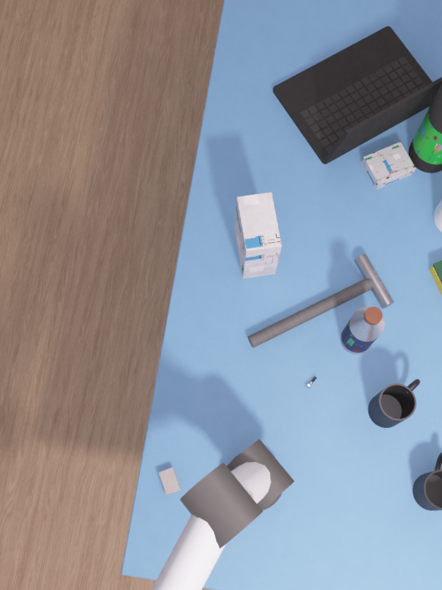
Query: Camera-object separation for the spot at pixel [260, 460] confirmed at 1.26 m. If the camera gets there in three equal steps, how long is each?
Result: It works out to 0.42 m.
